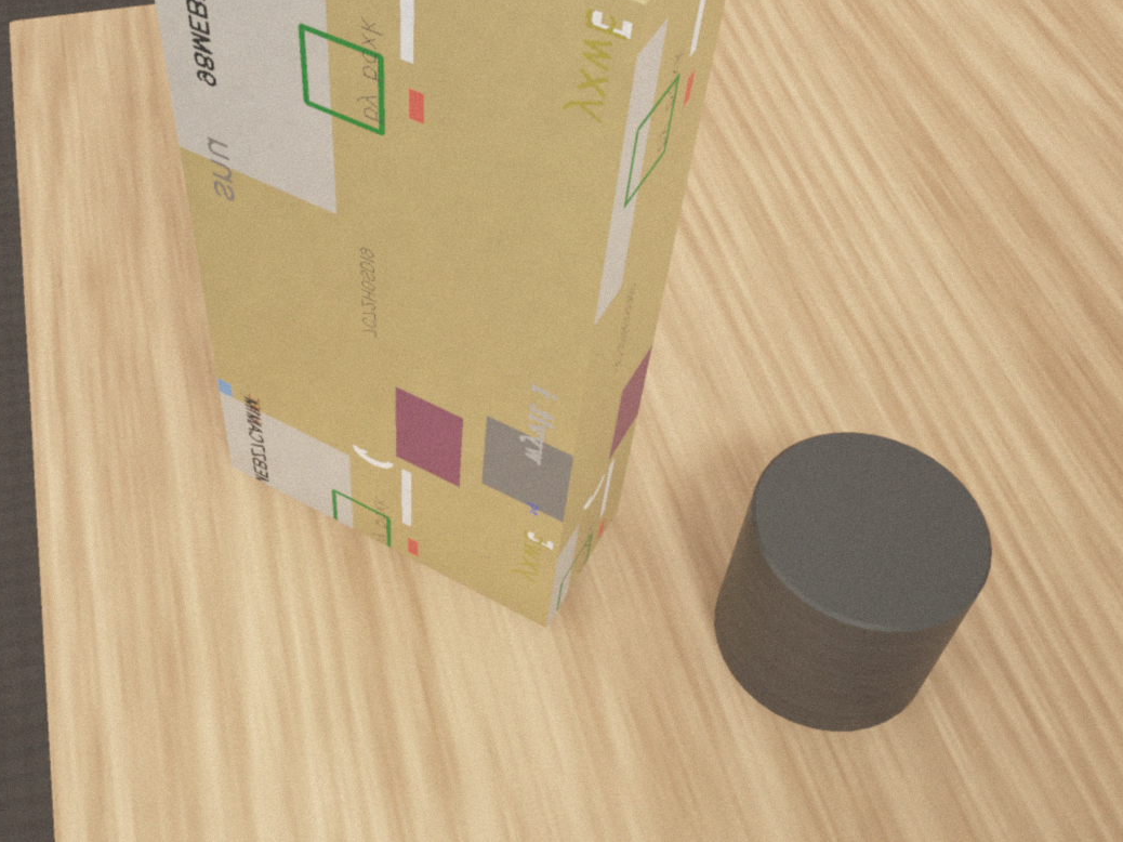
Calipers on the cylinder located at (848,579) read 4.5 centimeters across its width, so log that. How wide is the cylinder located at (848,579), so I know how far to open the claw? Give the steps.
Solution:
True span ~ 4.5 cm (given)
There's nothing to calculate: the width is 4.5 cm.
